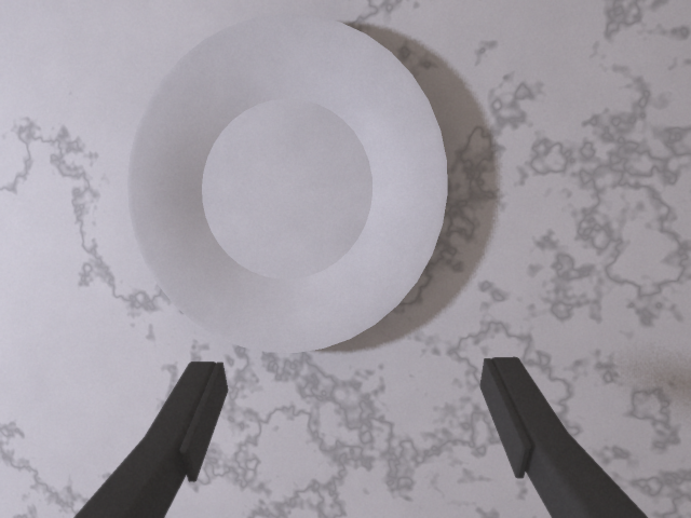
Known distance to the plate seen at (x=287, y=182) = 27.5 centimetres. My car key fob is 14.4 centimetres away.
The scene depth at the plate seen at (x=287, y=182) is 27.5 centimetres.
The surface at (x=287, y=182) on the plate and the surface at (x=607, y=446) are 25.1 centimetres apart.
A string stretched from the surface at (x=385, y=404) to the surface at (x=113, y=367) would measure 20.2 centimetres.
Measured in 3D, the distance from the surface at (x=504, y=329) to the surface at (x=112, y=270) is 27.4 centimetres.
